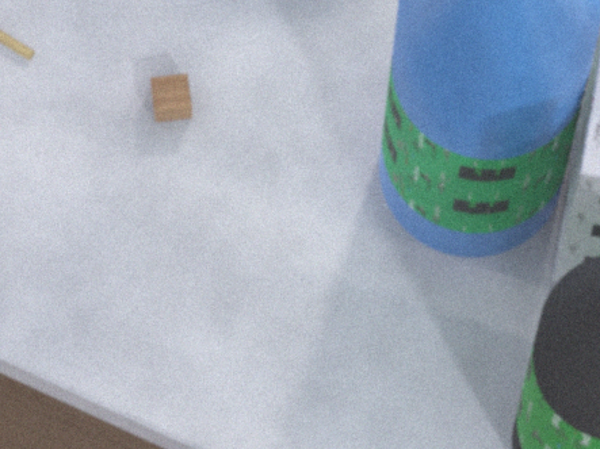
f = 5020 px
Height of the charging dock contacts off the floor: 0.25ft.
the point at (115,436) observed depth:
10.9ft
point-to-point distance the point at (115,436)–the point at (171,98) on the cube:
3.2ft
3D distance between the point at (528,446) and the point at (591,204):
0.4ft
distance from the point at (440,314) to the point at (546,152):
0.5ft
